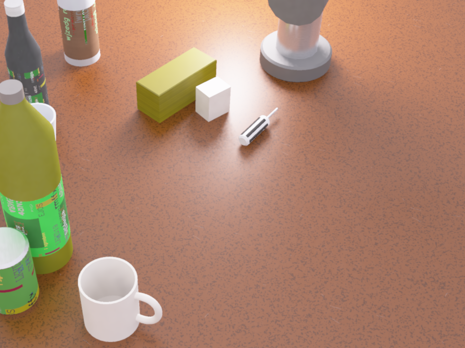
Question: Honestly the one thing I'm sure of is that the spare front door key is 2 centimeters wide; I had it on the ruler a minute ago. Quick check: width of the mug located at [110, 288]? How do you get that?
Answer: Distance ≈ 99.5 cm
Opposite edges: (83, 312), (137, 285)
Apparent size = √((137 - 83)² + (312 - 285)²) = 60 px
Focal length ≈ 760 px
Actual size = distance × apparent size / focal length = 99.5 × 60 / 760 = 7.9 cm
